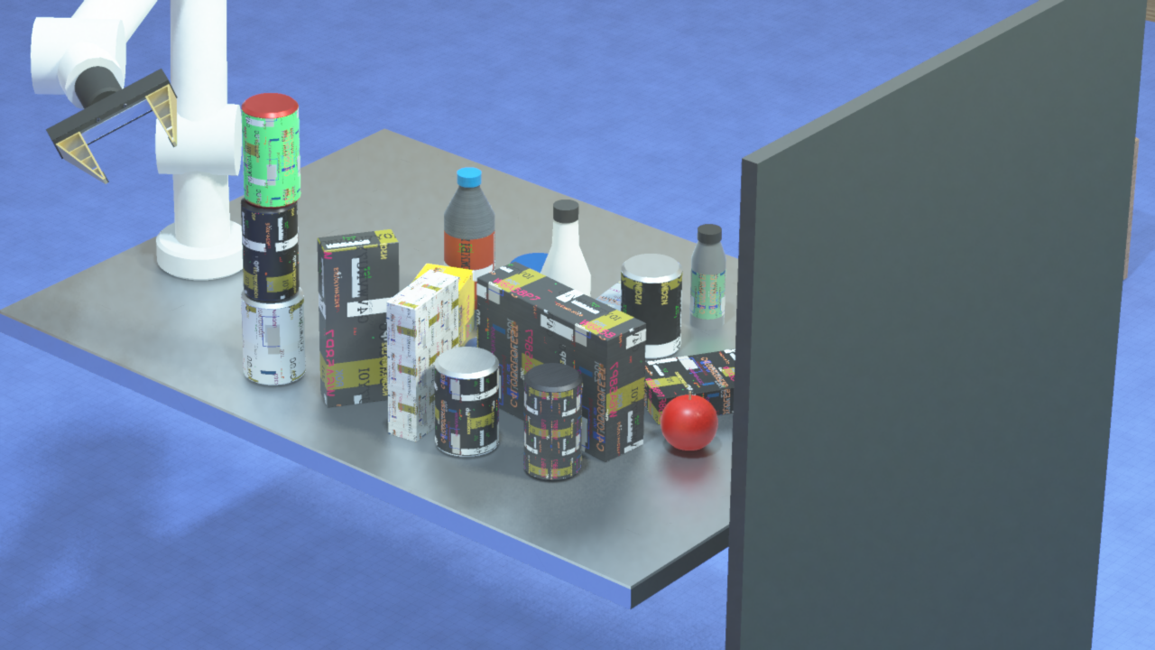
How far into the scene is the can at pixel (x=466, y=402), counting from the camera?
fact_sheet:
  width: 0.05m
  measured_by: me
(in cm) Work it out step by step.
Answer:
Real size: about 5.0 cm, as given
Edges: (435, 402), (498, 402)
Size in the image = 498 - 435 = 63 px
Focal length: about 3850 px
Depth = focal length * real size / size in the image = 3850 * 5.0 / 63 = 305.6 cm
